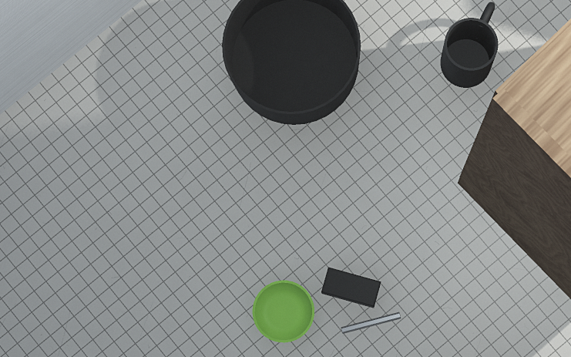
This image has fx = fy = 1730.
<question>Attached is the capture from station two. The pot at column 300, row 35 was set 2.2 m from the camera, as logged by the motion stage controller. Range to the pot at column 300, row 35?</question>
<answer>2.2 m.</answer>
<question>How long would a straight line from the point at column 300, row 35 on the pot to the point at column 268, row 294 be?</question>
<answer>0.3 m</answer>
